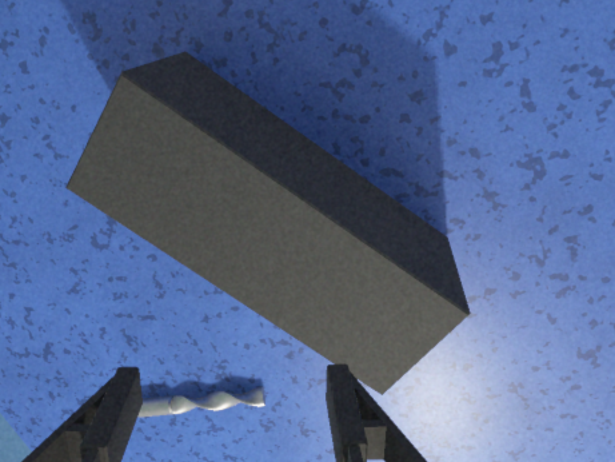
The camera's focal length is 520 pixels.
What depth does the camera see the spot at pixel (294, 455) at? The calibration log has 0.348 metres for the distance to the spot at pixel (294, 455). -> 0.348 metres
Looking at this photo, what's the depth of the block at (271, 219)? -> about 0.199 metres
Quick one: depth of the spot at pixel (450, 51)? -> about 0.235 metres
